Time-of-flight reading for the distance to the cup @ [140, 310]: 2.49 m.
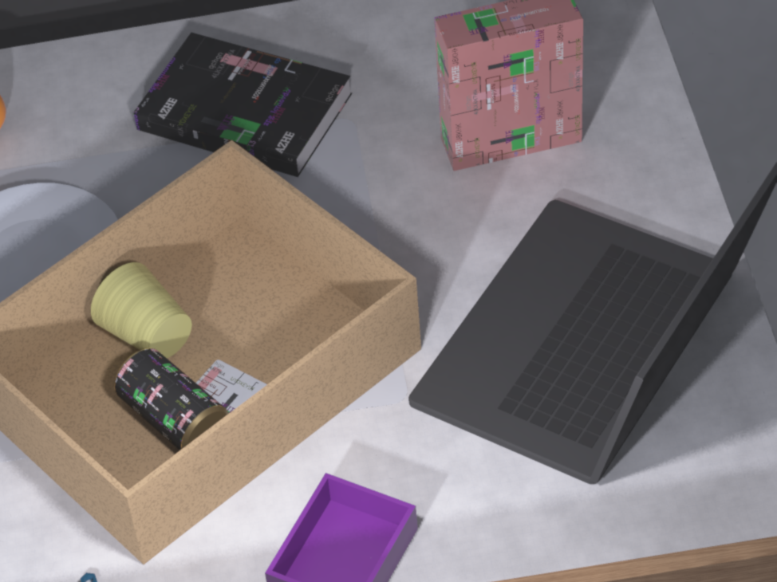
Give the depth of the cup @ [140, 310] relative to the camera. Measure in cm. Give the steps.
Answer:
Distance from the camera = 249.0 cm (from the question)
No estimate is needed, so the answer is 249.0 cm.
